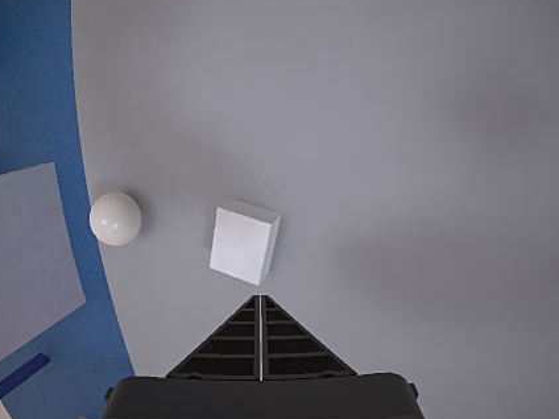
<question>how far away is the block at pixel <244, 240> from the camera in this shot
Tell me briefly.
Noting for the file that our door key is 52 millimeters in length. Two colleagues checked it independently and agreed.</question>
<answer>That's 209 millimeters.</answer>
